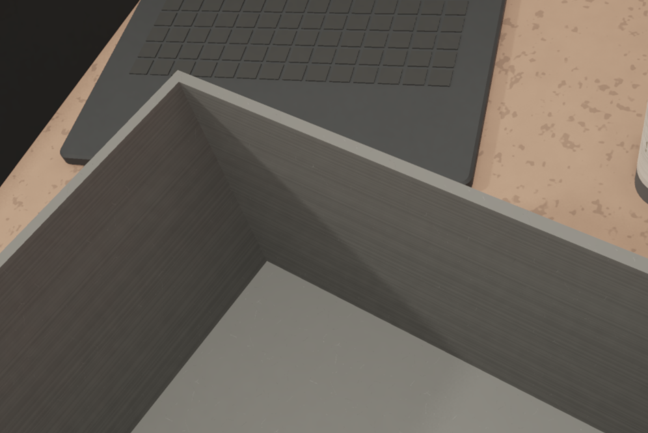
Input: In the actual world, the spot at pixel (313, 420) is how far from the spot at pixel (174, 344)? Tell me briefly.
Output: Around 0.096 meters, point to point.
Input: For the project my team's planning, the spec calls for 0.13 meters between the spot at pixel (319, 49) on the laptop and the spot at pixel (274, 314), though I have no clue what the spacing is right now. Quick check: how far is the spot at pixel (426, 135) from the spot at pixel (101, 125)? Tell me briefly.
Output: Close to 0.256 meters.
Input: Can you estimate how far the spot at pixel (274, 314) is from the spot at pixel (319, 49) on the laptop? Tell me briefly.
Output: Just about 0.23 meters.
